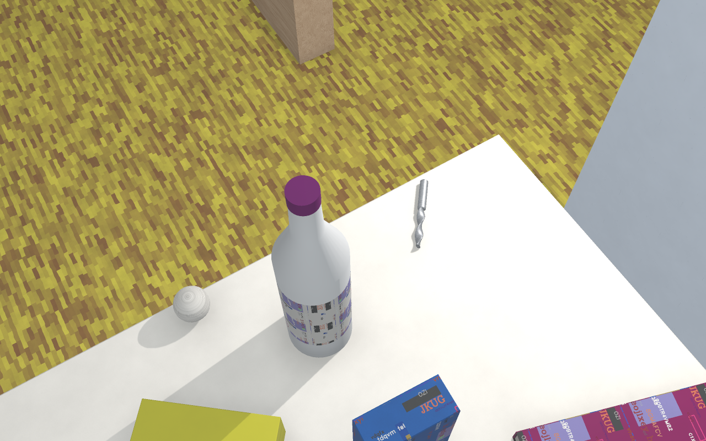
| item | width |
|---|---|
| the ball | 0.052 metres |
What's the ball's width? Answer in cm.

5.2cm

